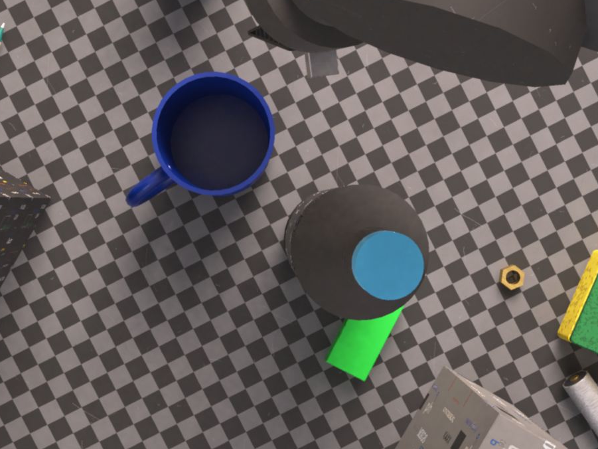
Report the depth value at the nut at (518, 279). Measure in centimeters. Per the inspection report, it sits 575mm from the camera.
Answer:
57.5
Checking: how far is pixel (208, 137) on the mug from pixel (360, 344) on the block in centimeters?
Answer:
15
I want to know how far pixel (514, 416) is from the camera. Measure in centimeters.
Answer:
48.7
